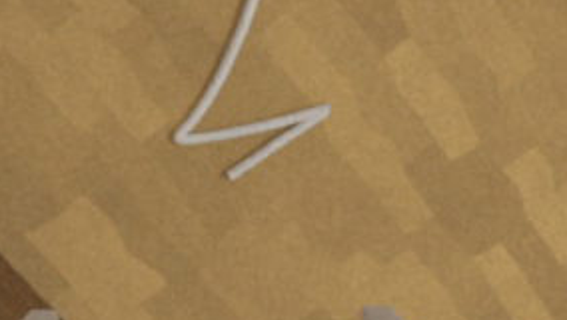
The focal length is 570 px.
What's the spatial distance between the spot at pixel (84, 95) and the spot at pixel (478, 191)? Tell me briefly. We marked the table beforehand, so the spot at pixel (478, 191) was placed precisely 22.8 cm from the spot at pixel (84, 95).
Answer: From the spot at pixel (84, 95) to the spot at pixel (478, 191) it is 22.8 cm.
